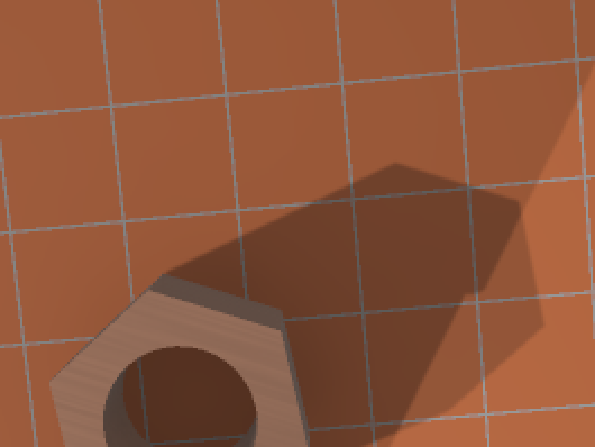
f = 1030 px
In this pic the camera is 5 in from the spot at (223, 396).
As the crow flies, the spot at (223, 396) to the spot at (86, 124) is 1.5 in.
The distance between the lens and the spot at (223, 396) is 5 in.
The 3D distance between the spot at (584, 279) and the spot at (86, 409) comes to 2.4 in.
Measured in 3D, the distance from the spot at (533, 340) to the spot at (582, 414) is 0.4 in.
